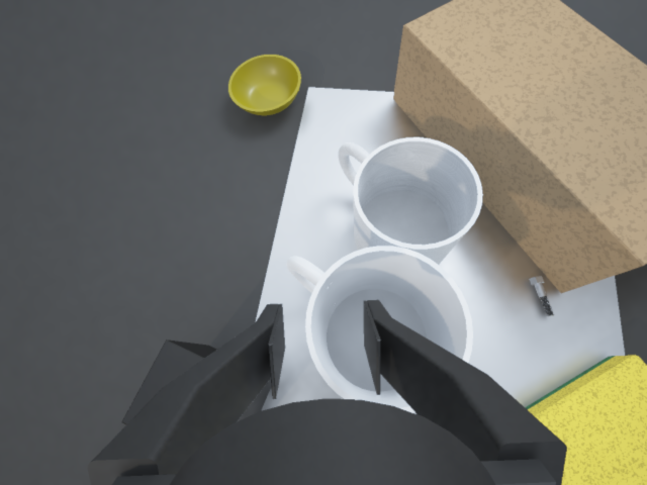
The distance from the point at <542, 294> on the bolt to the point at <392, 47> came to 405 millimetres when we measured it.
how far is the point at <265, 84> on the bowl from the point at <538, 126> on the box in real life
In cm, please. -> about 36.7 cm
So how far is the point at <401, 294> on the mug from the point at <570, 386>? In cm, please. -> about 17.5 cm
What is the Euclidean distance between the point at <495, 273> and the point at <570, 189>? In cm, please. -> about 12.2 cm
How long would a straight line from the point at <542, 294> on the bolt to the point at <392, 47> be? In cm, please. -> 40.5 cm
